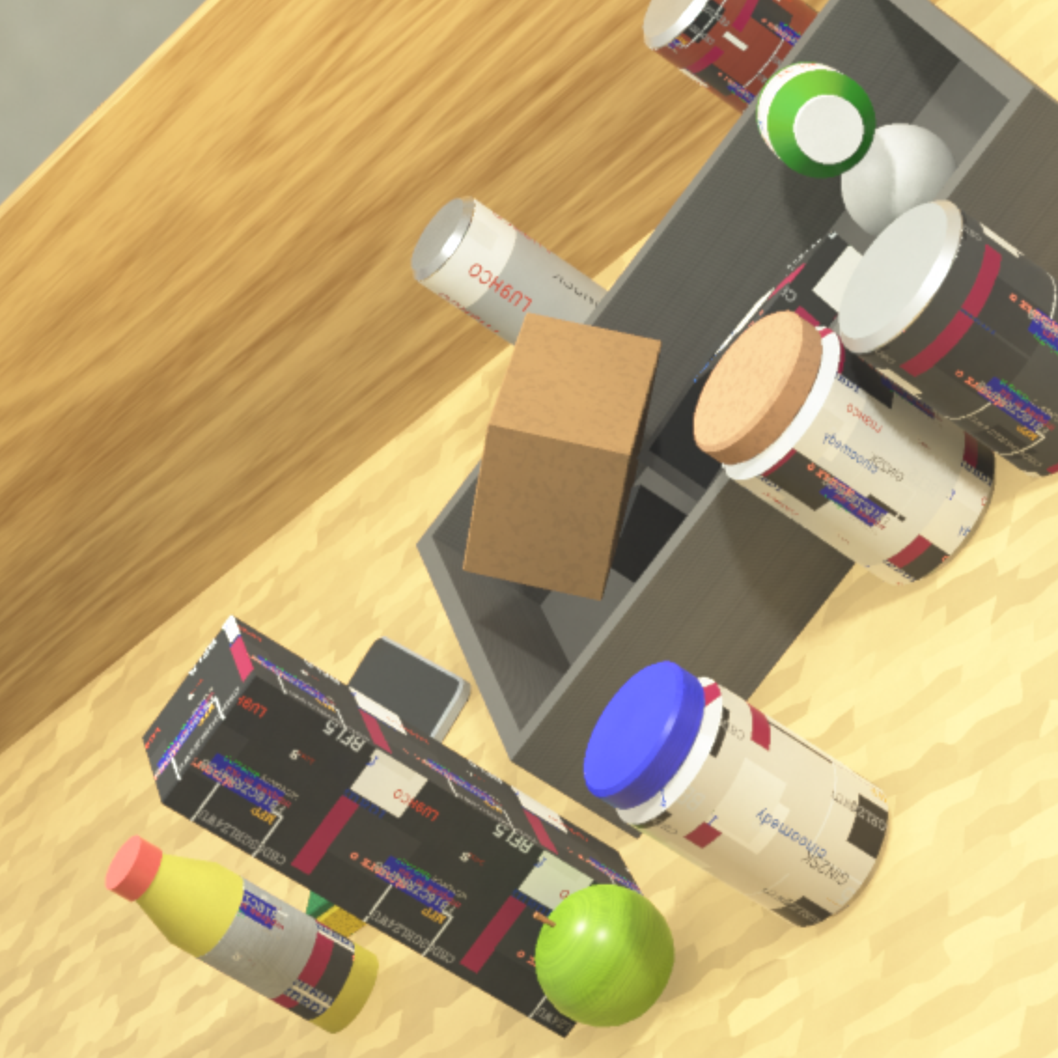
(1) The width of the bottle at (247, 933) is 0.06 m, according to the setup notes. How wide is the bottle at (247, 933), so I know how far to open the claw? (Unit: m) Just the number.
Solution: 0.06
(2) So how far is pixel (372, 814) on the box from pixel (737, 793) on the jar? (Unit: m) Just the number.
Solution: 0.26
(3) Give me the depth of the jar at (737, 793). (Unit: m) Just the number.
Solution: 1.91
